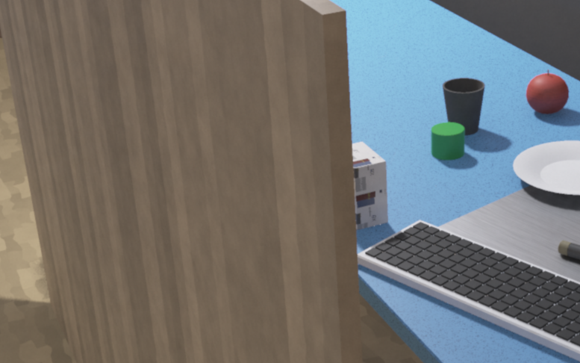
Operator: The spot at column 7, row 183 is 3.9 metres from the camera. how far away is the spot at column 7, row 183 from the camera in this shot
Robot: 3.9 metres from the camera.
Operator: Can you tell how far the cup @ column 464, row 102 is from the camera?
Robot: 1.88 metres.
